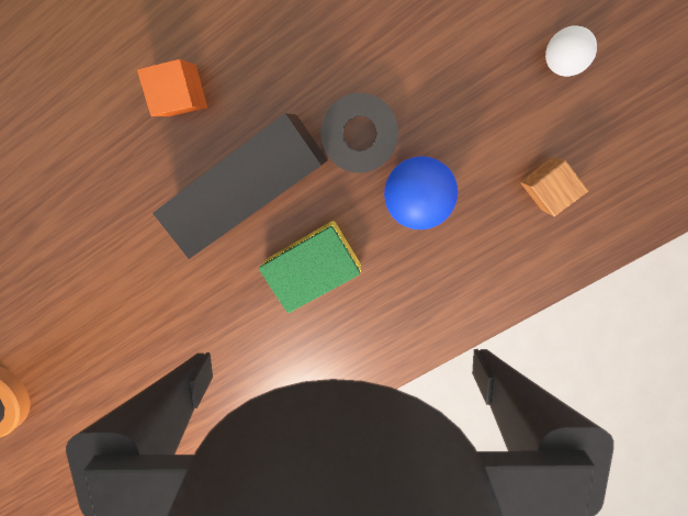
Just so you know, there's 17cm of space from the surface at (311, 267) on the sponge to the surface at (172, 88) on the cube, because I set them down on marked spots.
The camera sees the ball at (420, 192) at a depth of 33.4cm.
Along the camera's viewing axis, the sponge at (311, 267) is 38.5cm out.
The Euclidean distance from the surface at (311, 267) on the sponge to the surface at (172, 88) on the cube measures 17cm.
